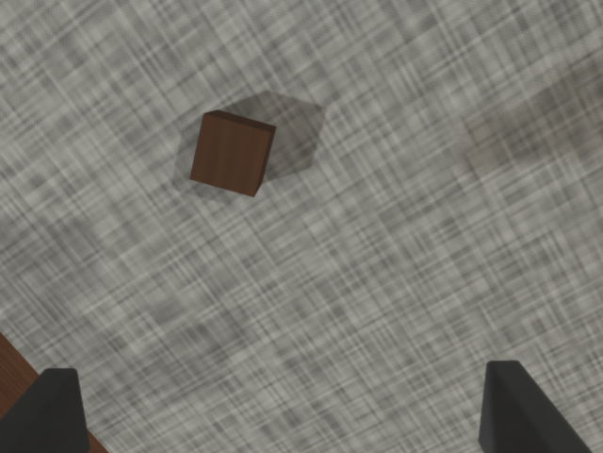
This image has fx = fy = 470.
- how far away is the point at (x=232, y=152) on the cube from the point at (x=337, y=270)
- Somewhere around 78 millimetres.
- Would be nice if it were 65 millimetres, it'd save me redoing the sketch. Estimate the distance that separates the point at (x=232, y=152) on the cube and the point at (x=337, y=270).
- About 78 millimetres apart.
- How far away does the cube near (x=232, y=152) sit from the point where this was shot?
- Approximately 185 millimetres.
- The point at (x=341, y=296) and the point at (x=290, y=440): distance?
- That's roughly 89 millimetres.
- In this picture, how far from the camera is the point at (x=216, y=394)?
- Roughly 249 millimetres.
